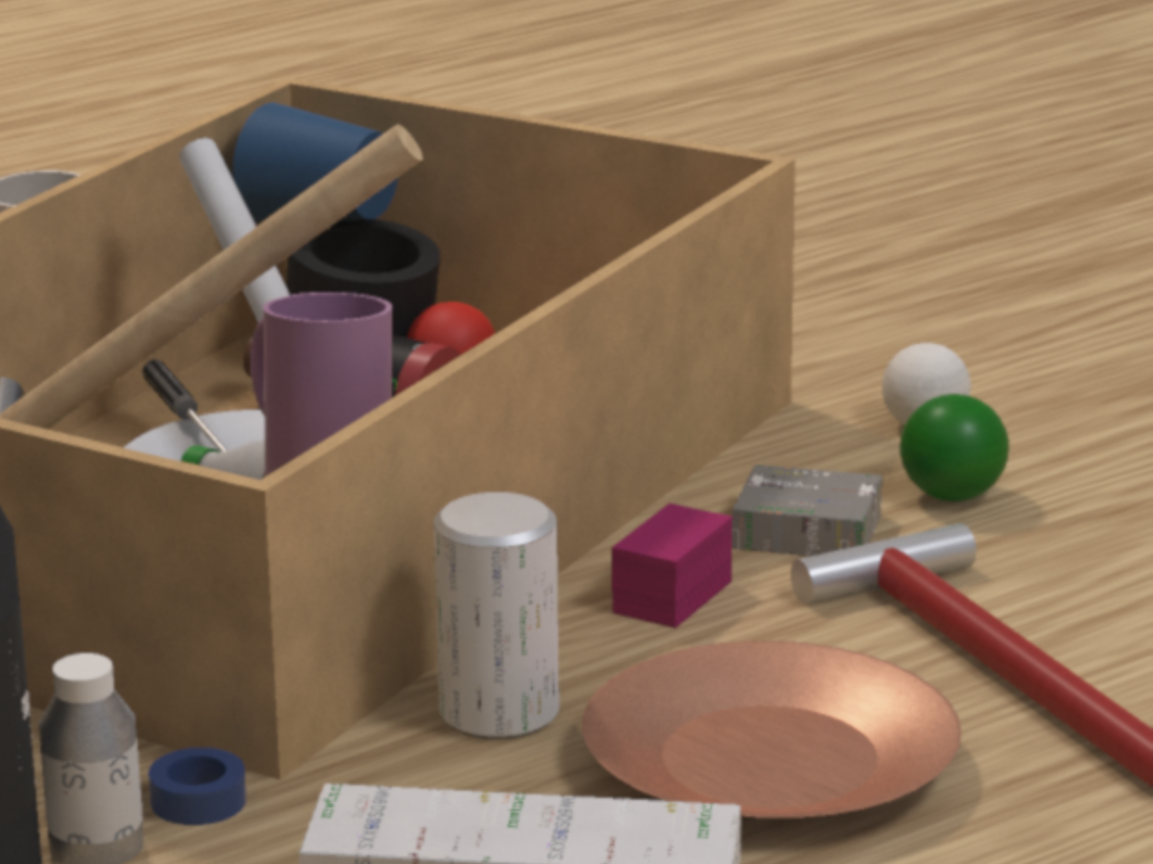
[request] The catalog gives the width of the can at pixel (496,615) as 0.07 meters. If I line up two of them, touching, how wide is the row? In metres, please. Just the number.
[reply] 0.14
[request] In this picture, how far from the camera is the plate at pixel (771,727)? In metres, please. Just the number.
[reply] 1.98
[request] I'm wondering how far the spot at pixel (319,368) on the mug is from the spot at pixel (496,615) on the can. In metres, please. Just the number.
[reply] 0.19
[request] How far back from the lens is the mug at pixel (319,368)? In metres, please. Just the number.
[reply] 2.03
